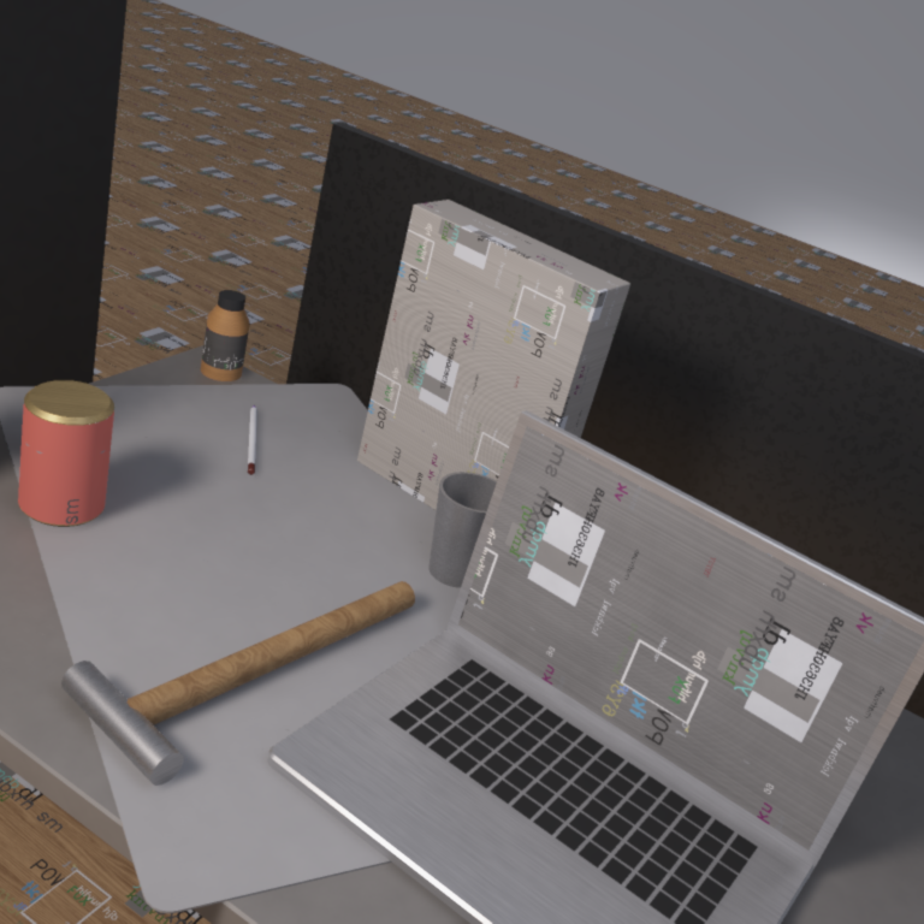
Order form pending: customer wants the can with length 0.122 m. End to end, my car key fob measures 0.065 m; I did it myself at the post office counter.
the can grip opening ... 0.072 m
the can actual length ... 0.125 m
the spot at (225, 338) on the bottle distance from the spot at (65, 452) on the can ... 0.358 m
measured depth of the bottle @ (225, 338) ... 1.289 m
